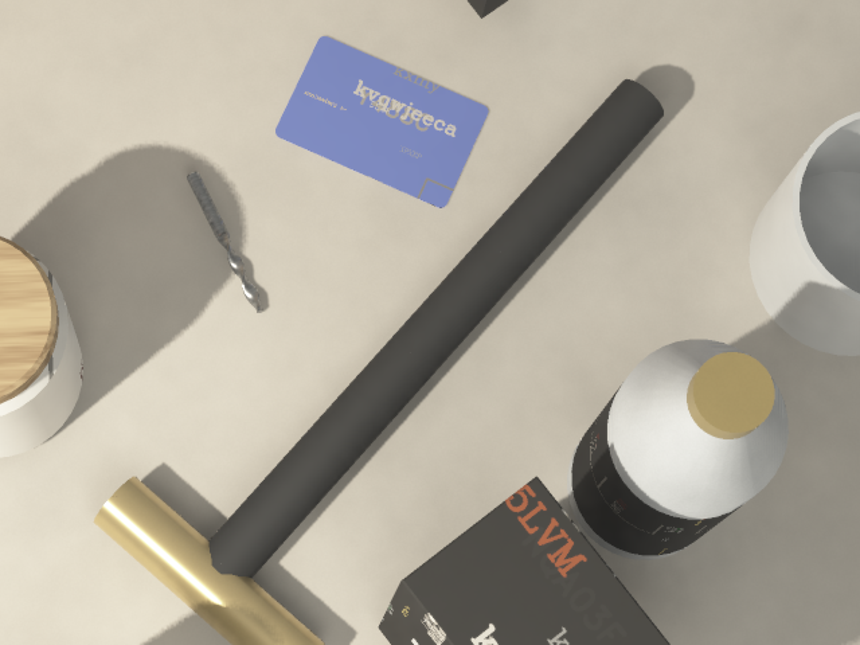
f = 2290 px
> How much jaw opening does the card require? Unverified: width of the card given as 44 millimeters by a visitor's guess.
54 millimeters.
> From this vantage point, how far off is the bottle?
861 millimeters.
